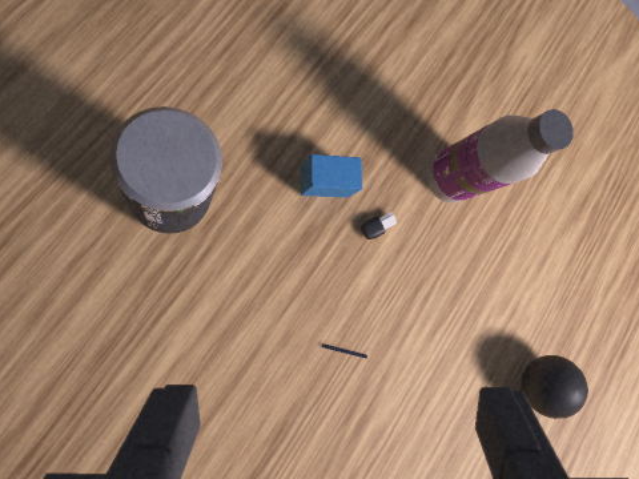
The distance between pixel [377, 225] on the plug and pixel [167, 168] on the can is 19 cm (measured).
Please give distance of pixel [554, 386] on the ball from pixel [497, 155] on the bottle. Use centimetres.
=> 19.6 centimeters.
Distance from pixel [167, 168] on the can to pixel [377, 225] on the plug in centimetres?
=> 19 centimeters.
